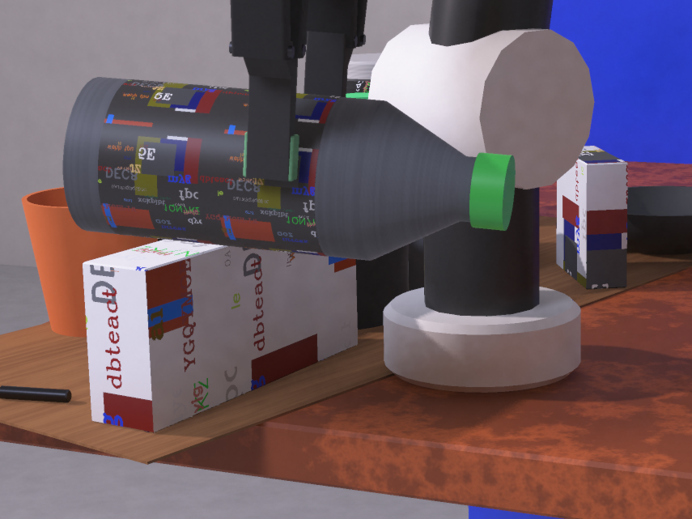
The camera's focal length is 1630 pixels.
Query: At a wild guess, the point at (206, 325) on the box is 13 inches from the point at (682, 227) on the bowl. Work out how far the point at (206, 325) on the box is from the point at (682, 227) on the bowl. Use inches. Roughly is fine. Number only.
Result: 17
